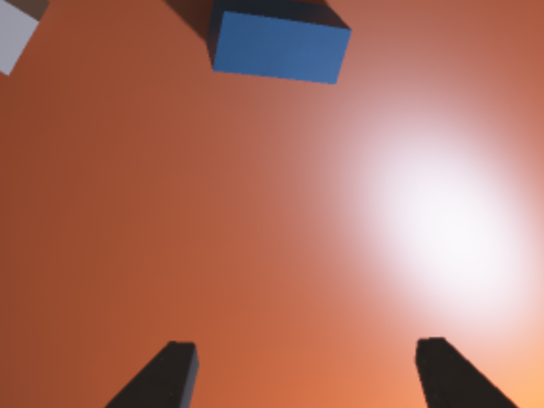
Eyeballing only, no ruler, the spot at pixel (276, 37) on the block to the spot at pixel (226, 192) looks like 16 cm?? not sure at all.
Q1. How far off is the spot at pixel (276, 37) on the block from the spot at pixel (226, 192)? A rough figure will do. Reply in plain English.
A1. Taking depth into account, the spot at pixel (276, 37) on the block and the spot at pixel (226, 192) are 13 cm apart.

